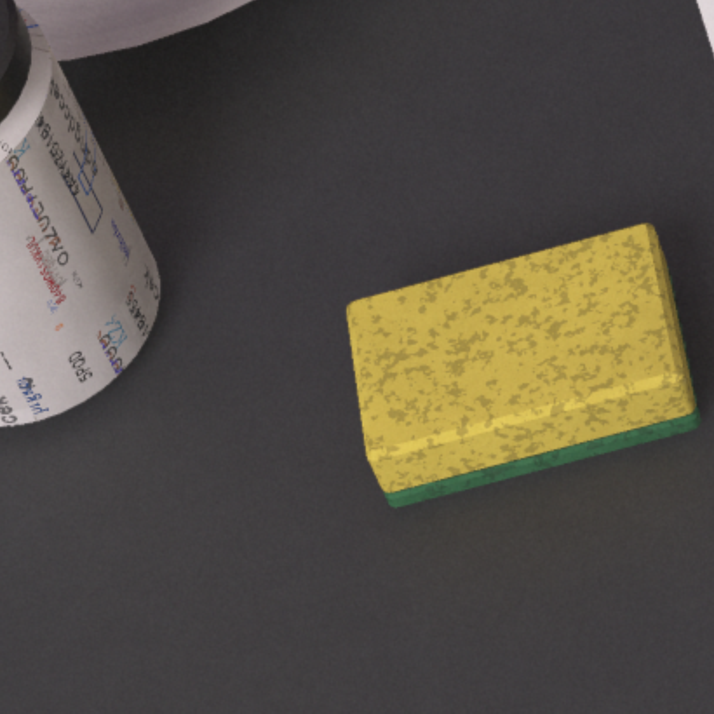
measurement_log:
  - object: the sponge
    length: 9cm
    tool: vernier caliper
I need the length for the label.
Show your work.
Physical size = 9.0 cm (your figure)
No estimate is needed, so the answer is 9.0 cm.
